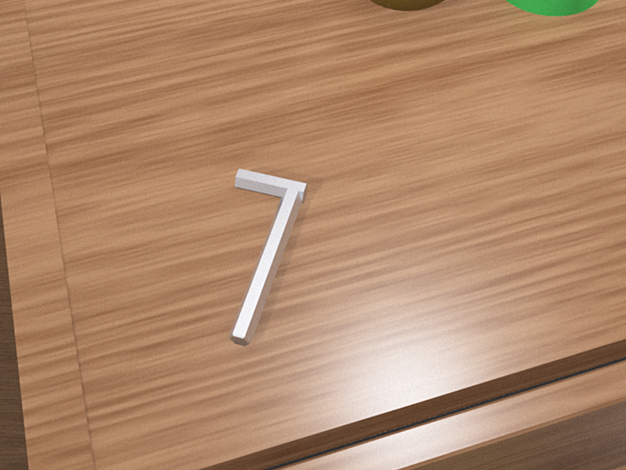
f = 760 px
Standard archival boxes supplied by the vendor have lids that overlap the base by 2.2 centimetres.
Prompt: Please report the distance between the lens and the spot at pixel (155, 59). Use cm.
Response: 29.1

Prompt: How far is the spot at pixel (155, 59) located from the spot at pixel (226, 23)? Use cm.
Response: 3.3

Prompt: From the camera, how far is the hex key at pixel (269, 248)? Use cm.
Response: 23.5

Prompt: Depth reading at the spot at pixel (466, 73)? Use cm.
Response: 28.5

